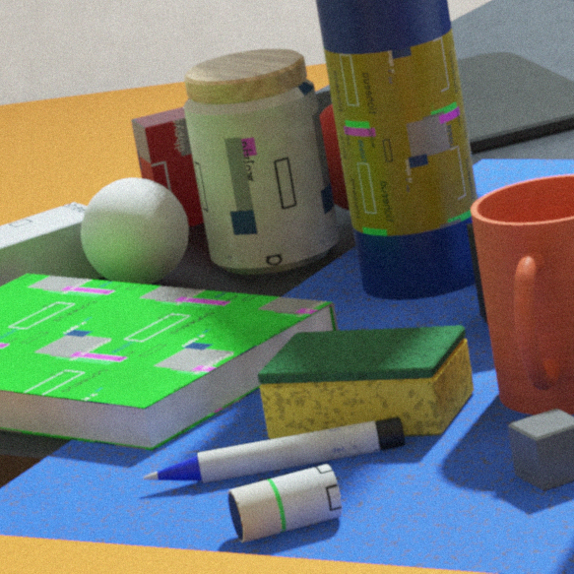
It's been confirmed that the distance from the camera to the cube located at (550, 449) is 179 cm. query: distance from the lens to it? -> The cube located at (550, 449) sits 179 cm from the camera.
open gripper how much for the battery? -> For the battery, the width is 3 cm.
